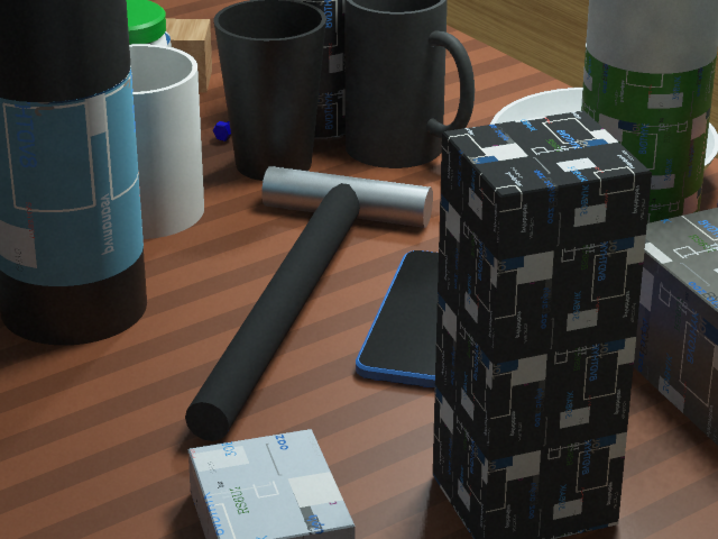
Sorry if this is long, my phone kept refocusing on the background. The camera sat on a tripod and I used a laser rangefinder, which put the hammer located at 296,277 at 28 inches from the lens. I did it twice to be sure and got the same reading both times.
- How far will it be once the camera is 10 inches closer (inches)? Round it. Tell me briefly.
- That comes to 18 inches.
